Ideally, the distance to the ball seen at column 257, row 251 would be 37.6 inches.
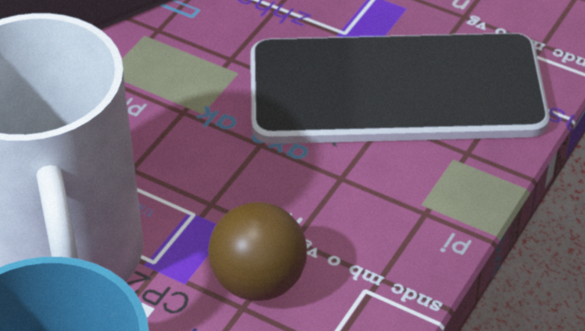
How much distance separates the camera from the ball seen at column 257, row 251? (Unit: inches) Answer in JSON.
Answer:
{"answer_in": 24.8}
